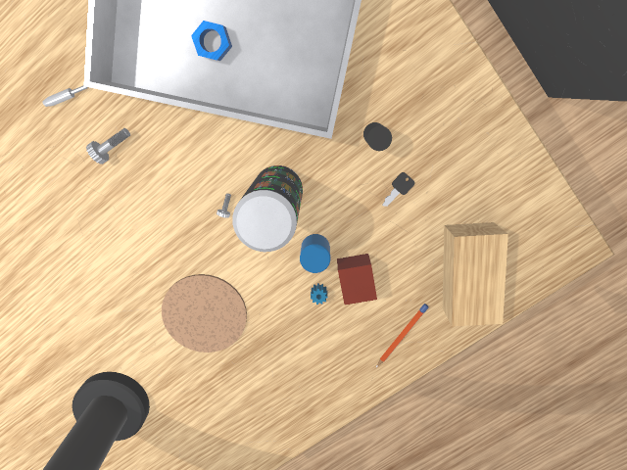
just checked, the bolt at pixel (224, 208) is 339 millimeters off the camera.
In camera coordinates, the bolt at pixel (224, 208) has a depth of 339 millimeters.
